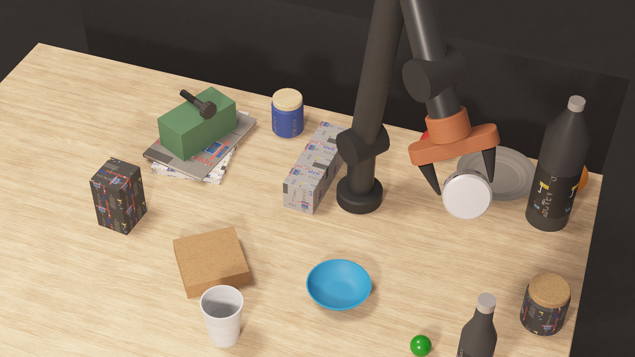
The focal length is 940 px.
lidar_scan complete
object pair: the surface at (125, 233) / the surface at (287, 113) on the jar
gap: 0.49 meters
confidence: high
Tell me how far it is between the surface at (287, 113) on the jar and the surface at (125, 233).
0.49 meters

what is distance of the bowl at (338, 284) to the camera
2.01 meters

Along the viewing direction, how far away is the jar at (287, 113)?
2.29 meters

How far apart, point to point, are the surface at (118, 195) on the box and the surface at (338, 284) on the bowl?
0.51 meters

